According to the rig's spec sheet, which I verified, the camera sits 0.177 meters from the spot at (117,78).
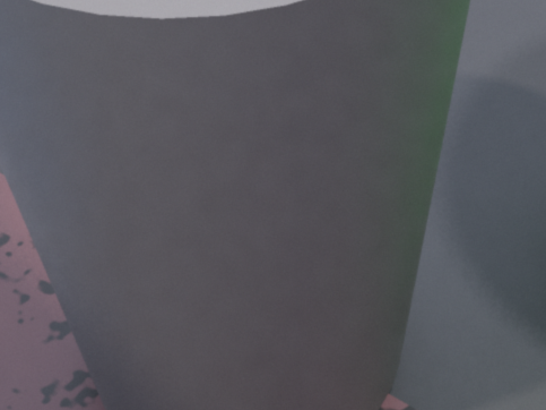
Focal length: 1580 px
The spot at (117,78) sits 0.177 meters from the camera.
